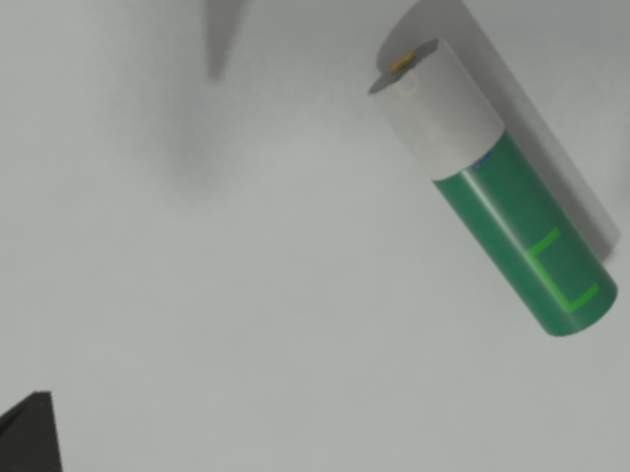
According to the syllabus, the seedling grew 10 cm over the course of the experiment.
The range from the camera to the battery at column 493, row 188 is 16 cm.
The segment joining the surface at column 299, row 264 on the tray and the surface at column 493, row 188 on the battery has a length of 5 cm.
